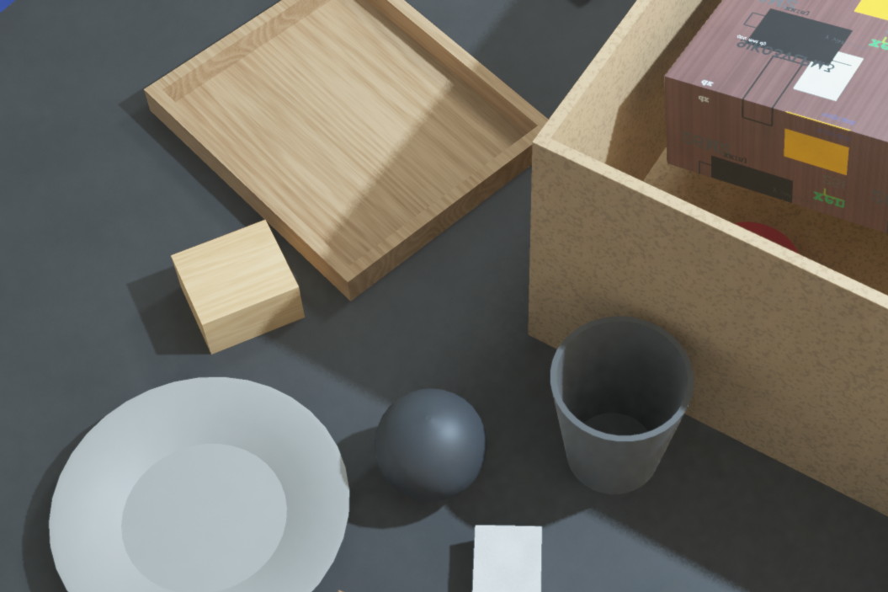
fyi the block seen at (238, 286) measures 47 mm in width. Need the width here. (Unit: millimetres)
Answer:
47 mm
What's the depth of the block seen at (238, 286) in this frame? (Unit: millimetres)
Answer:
711 mm
